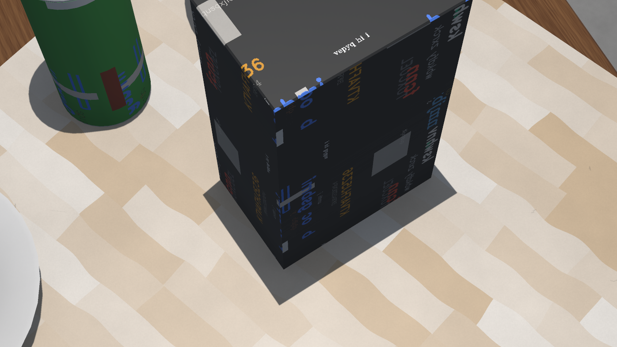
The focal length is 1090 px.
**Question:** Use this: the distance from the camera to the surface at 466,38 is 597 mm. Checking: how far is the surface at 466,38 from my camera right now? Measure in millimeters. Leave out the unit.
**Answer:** 597

